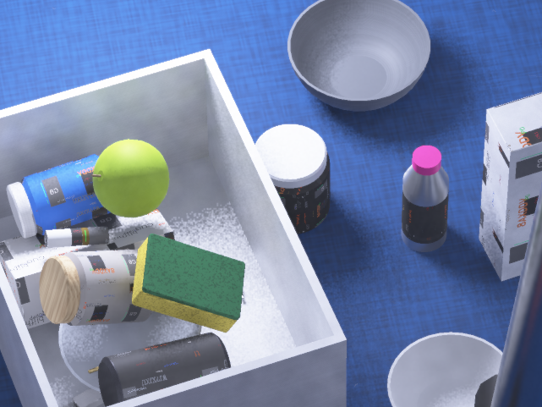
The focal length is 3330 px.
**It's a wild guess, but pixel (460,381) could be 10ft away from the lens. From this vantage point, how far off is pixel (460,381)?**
11.3ft

